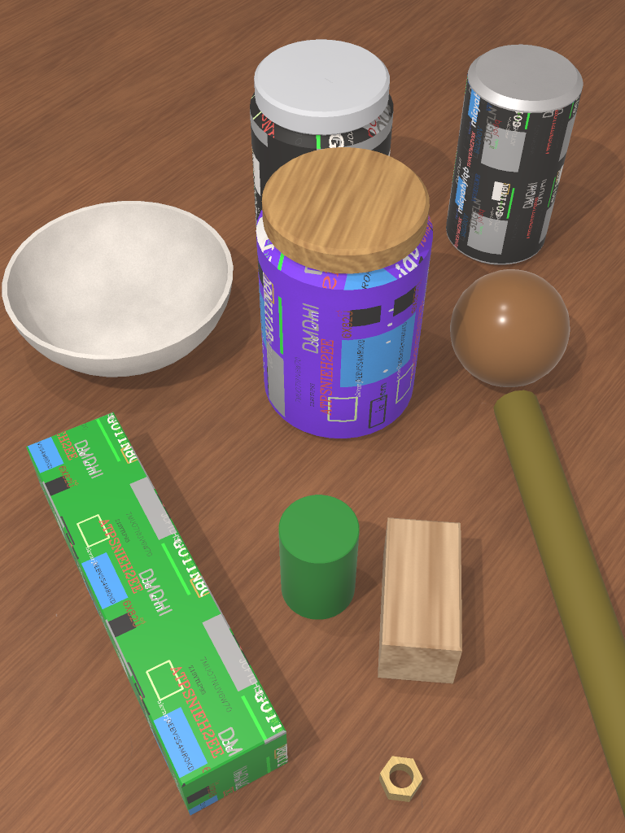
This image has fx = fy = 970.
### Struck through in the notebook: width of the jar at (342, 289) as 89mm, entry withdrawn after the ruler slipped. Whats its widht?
Around 82mm

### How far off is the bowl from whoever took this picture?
Around 615mm

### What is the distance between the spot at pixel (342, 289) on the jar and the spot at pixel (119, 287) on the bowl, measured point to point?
Around 214mm

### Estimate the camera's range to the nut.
Around 426mm

